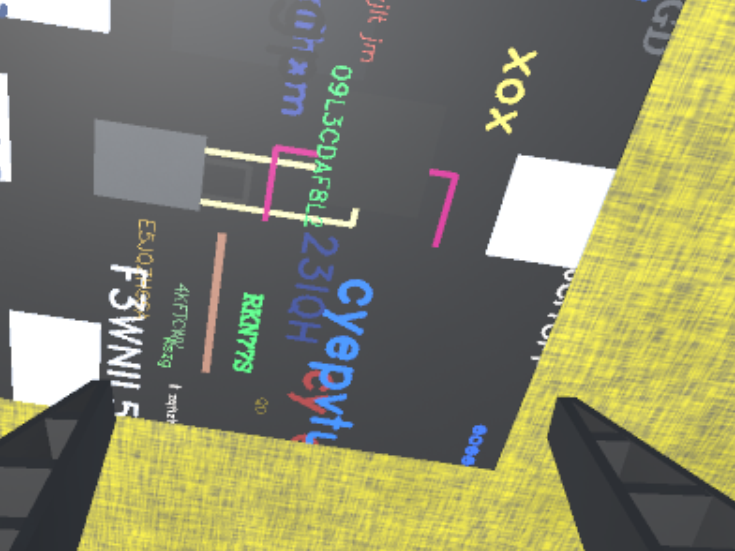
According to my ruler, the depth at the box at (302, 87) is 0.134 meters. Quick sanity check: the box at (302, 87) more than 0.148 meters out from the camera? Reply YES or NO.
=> NO
